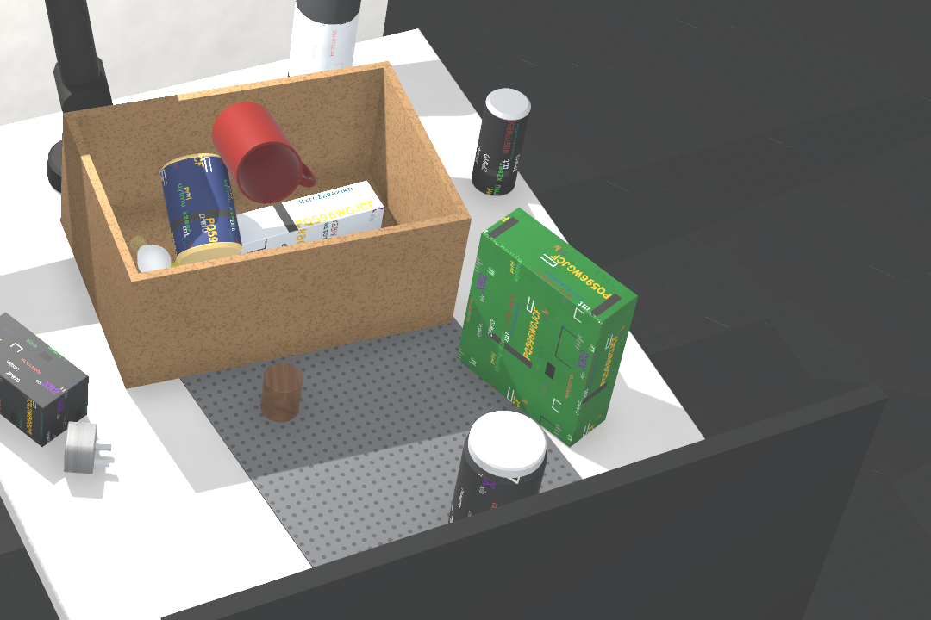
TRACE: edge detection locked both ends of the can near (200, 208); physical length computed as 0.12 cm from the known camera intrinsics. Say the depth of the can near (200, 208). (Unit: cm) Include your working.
0.12 cm can't be right, so I'll go by the picture.
Actual size ≈ 11.7 cm
Edges: (190, 155), (210, 259)
Apparent size = √((210 − 190)² + (259 − 155)²) = 106 px
Focal length ≈ 2560 px
Distance from the camera = focal length × actual size / apparent size = 2560 × 11.7 / 106 = 282.6 cm
